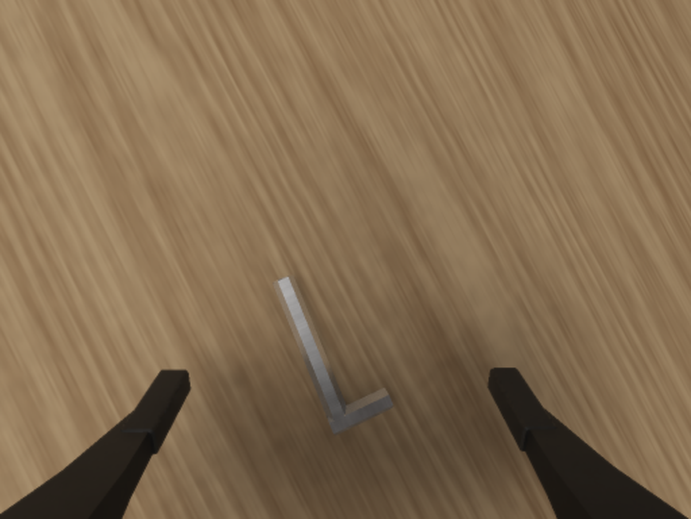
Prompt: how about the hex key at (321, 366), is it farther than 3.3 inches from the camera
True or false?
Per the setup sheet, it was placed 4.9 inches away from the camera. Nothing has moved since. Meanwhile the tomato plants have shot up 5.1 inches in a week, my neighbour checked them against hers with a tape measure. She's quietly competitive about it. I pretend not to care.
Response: True

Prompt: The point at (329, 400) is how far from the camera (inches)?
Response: The camera is 4.9 inches from the point at (329, 400).

